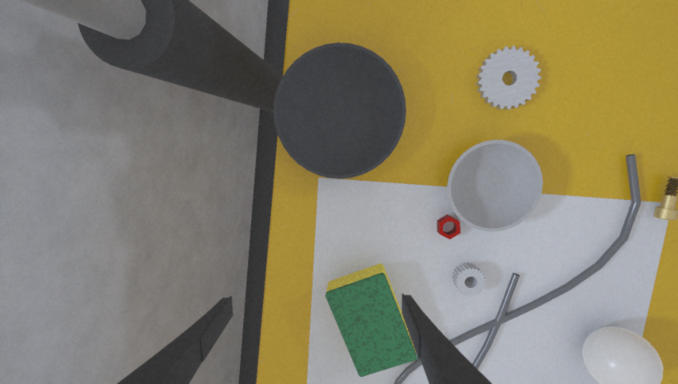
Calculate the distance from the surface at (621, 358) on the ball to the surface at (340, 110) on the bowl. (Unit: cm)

32.1

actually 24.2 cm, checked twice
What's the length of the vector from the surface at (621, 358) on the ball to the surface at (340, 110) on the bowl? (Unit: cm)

24.2

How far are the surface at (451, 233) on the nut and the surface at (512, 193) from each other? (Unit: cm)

5

